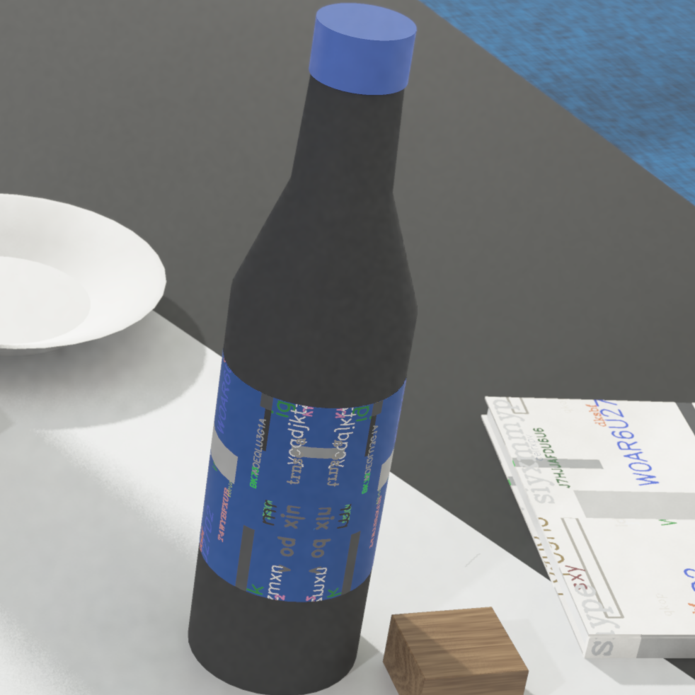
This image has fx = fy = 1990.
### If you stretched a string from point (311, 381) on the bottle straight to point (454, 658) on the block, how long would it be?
~0.12 m

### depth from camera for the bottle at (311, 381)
0.614 m or so.

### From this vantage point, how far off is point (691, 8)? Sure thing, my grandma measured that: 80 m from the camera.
I think there's been a mix-up: it looks like 3.636 m, not 80 m.

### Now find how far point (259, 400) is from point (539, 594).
approx 0.176 m

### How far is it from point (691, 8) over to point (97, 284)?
Looks like 2.899 m.

